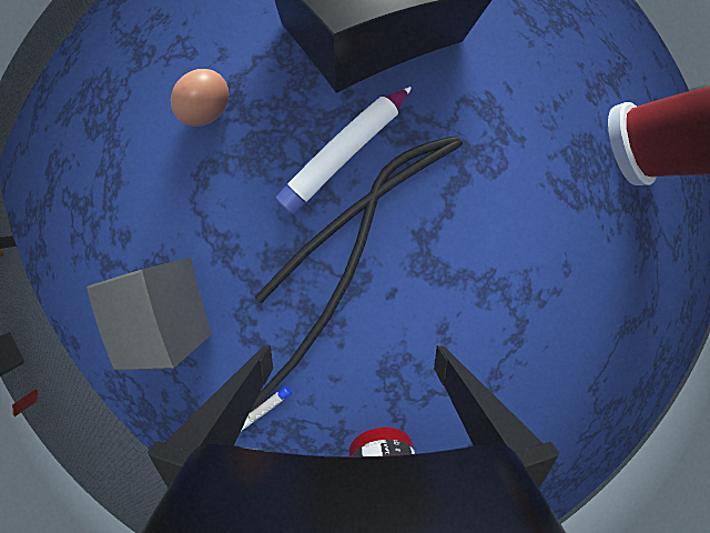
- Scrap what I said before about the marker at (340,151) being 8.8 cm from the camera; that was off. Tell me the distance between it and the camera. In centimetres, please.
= 15.1
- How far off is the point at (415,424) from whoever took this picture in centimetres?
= 19.8
